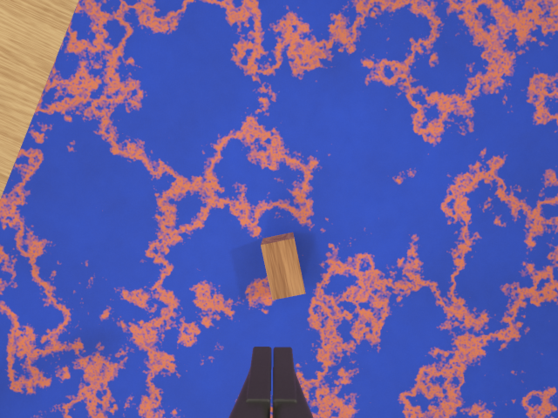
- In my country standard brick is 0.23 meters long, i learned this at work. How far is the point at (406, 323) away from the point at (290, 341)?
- 0.098 meters
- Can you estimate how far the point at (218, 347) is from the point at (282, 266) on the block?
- 0.101 meters
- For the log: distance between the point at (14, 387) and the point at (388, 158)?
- 0.372 meters
